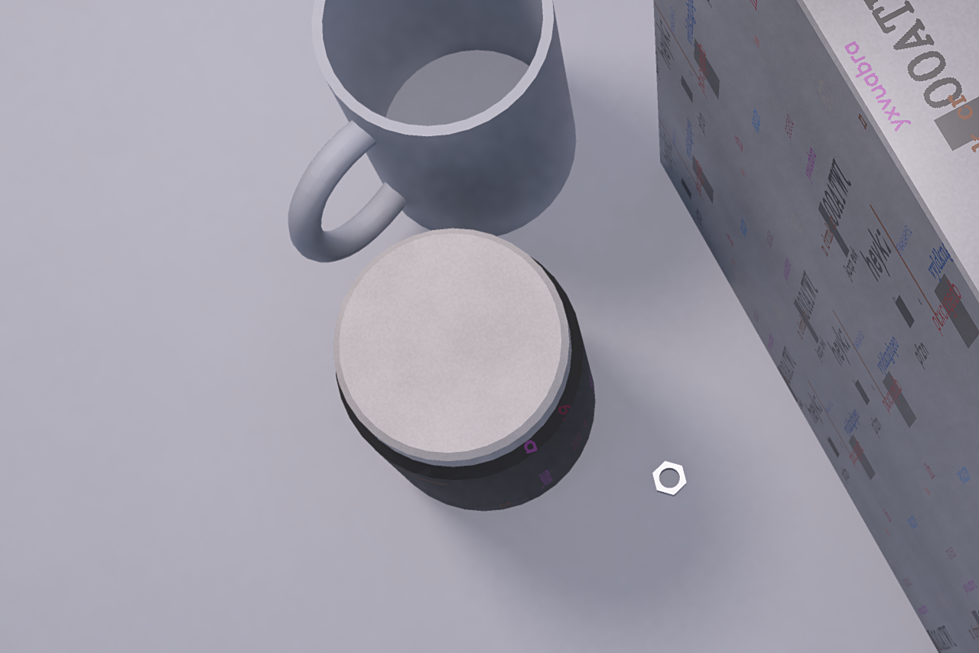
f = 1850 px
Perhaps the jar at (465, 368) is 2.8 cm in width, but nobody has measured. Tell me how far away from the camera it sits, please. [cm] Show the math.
True size ≈ 7.1 cm
Edge pixels: (343, 403), (582, 339)
Apparent size = sqrt((582 - 343)^2 + (403 - 339)^2) = 247 px
Distance = focal length * true size / apparent size = 1850 * 7.1 / 247 = 53.2 cm
